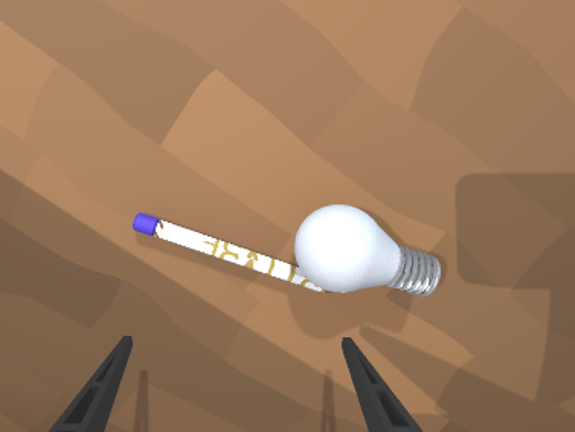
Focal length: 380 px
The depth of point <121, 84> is 14 centimetres.
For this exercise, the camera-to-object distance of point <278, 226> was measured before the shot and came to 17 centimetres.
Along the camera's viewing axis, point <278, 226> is 17 centimetres out.
